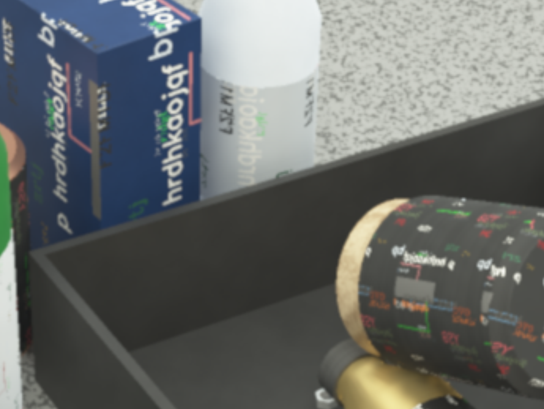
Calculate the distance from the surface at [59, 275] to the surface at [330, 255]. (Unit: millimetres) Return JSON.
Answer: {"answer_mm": 168}
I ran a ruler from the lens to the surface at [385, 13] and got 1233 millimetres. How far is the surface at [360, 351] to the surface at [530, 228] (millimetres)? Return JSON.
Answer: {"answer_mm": 128}
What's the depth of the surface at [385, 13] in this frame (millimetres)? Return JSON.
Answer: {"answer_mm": 1233}
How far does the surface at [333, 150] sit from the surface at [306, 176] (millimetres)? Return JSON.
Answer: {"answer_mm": 164}
